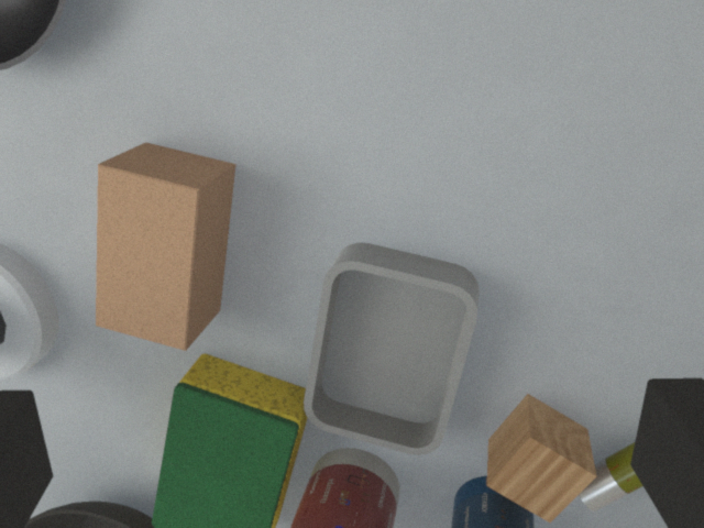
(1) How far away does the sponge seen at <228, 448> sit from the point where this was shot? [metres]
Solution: 0.374 m
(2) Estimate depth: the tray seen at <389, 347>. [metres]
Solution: 0.368 m
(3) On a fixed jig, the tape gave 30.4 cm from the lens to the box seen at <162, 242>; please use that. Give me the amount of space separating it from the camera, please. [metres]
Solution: 0.304 m
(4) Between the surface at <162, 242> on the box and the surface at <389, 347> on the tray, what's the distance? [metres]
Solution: 0.128 m
